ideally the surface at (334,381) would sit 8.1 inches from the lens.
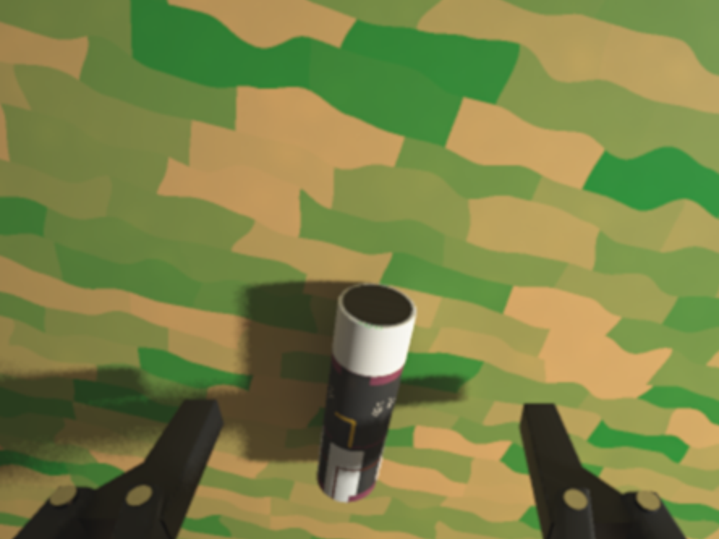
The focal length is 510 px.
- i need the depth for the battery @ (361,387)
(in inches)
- around 4.7 inches
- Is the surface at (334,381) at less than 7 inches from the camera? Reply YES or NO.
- YES
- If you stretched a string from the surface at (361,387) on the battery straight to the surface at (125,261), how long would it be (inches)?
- around 2.6 inches
